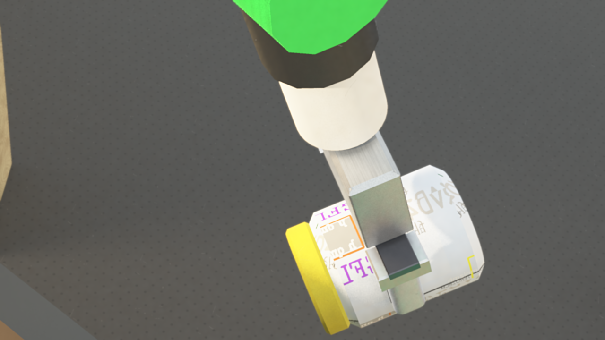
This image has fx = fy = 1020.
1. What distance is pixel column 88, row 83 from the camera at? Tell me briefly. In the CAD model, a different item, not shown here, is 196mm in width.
The distance between the lens and pixel column 88, row 83 is 2185mm.
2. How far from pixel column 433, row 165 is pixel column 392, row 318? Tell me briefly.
Between pixel column 392, row 318 and pixel column 433, row 165, the distance is 426mm.
